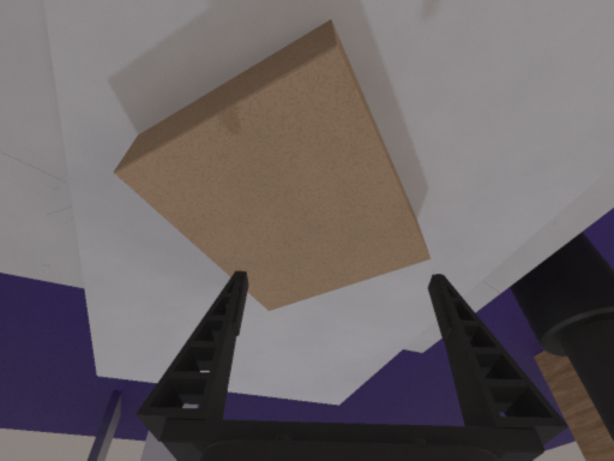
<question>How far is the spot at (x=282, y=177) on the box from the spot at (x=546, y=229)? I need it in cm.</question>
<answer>about 20.6 cm</answer>
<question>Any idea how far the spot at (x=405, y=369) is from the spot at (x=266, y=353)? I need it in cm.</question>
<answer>about 252.2 cm</answer>
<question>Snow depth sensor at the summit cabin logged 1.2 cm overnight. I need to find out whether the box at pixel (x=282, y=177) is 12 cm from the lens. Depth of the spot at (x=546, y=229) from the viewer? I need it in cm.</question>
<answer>about 25.4 cm</answer>
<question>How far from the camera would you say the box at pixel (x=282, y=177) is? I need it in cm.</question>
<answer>about 17.2 cm</answer>
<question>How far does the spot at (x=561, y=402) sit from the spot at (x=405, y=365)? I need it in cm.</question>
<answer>about 96.9 cm</answer>
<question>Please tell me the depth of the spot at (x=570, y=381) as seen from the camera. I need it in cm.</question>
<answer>about 221.2 cm</answer>
